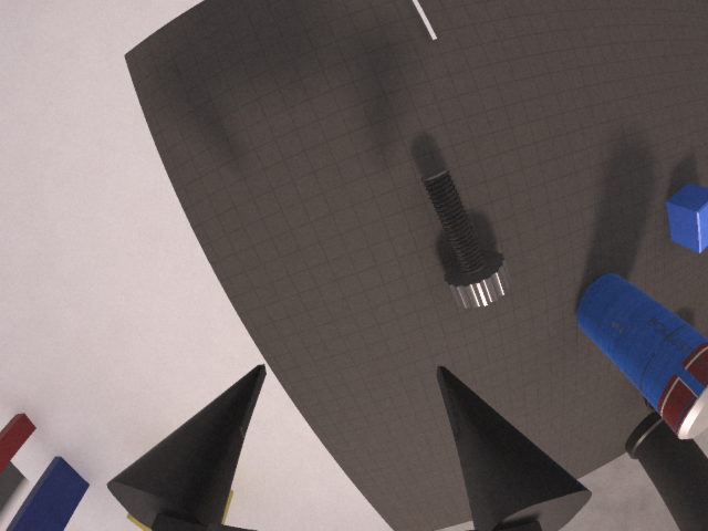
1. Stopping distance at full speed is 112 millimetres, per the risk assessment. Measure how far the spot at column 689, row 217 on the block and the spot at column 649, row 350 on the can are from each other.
The segment joining the spot at column 689, row 217 on the block and the spot at column 649, row 350 on the can has a length of 124 millimetres.
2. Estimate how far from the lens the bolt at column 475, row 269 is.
Along the camera's viewing axis, the bolt at column 475, row 269 is 178 millimetres out.
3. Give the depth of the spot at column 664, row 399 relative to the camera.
The spot at column 664, row 399 has a depth from the camera of 113 millimetres.
